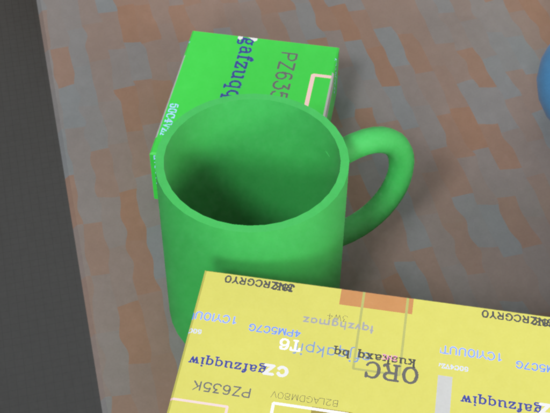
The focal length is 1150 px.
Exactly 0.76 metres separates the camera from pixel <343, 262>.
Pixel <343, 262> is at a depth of 0.76 metres.
